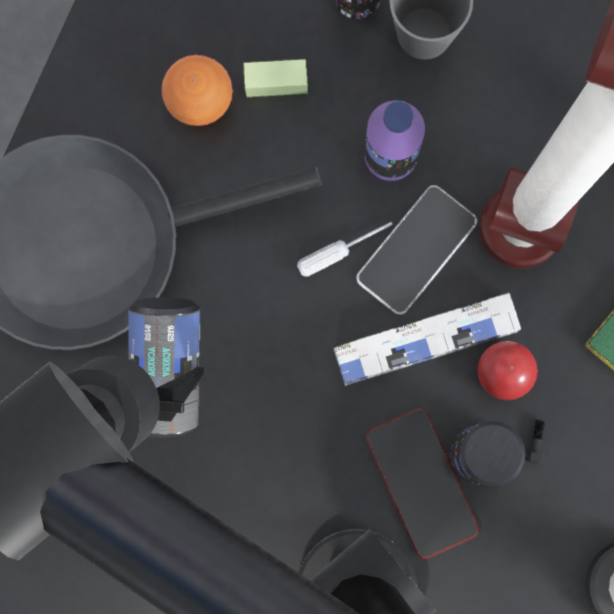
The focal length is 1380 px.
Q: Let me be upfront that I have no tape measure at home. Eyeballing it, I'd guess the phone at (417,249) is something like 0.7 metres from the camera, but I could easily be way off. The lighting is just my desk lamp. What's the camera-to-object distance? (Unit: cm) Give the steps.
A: Real size ≈ 6.7 cm
Endpoints: (393, 230), (440, 268)
Apparent size = √((440 - 393)² + (268 - 230)²) = 60 px
Depth = focal length · real size / apparent size = 1380 · 6.7 / 60 = 154.1 cm
